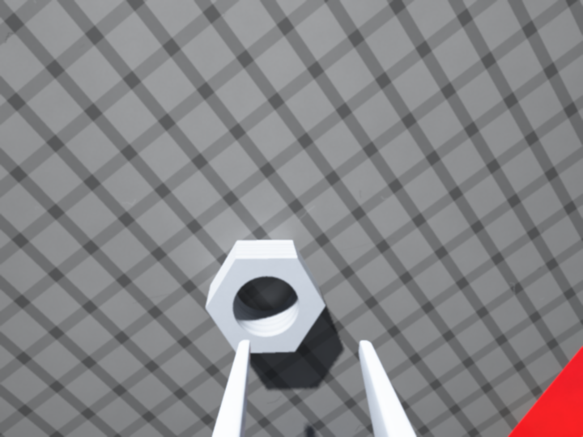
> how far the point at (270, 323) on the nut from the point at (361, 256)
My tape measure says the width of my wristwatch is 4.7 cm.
About 4.6 cm.
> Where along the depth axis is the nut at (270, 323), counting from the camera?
I'd estimate 16.7 cm.
